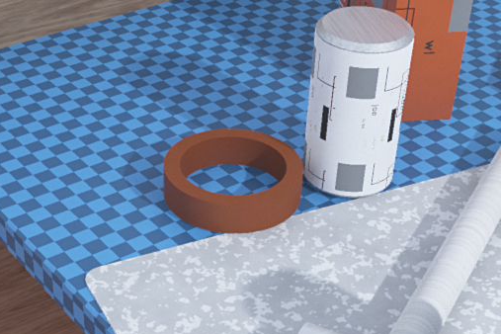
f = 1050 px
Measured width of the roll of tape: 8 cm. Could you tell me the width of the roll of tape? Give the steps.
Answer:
True size ≈ 8.0 cm (as stated)
So the width is 8.0 cm.
